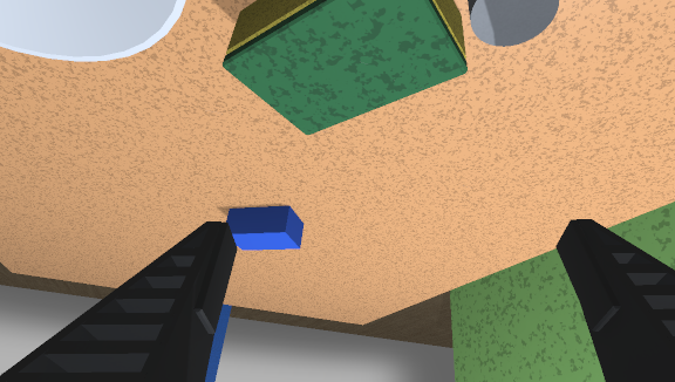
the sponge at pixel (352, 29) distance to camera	14 centimetres.
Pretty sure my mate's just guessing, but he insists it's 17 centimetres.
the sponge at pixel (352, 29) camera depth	14 centimetres.
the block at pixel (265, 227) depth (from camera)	35 centimetres.
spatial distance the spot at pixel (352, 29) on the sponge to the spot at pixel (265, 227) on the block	24 centimetres.
